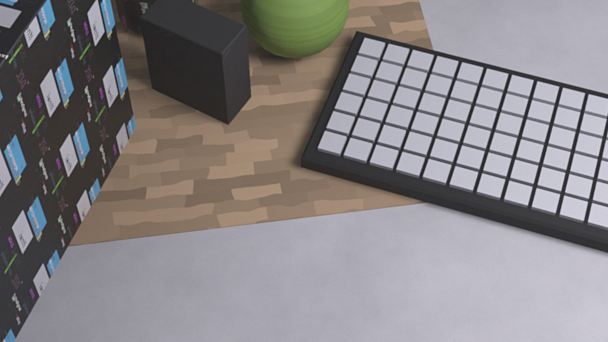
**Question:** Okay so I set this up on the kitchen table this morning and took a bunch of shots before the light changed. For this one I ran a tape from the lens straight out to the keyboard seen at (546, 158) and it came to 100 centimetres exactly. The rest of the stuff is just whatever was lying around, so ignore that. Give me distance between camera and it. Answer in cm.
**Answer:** The camera is 100 cm from the keyboard seen at (546, 158).

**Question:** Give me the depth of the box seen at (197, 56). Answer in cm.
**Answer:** 99.3 cm.

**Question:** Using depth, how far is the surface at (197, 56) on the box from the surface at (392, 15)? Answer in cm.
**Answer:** Straight line: 25.2 cm.

